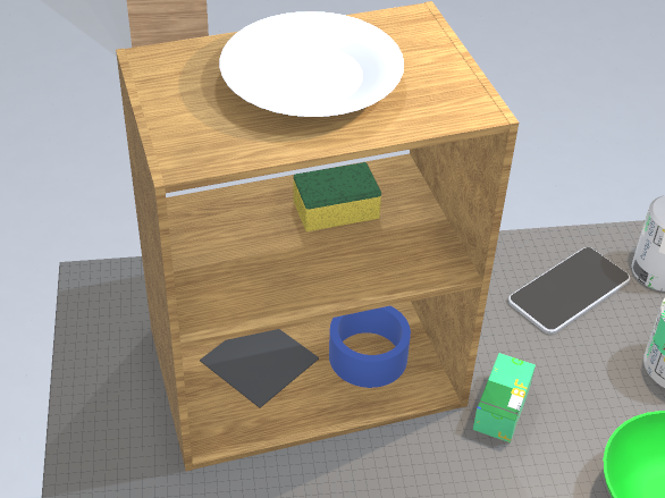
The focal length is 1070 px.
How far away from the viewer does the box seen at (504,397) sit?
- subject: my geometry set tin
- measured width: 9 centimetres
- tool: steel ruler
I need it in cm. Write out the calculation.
Actual span: about 4.6 cm
Edge pixels: (484, 390), (524, 404)
Span in pixels = sqrt((524 - 484)^2 + (404 - 390)^2) = 42 px
Depth = focal length * actual span / span in pixels = 1070 * 4.6 / 42 = 117.2 cm
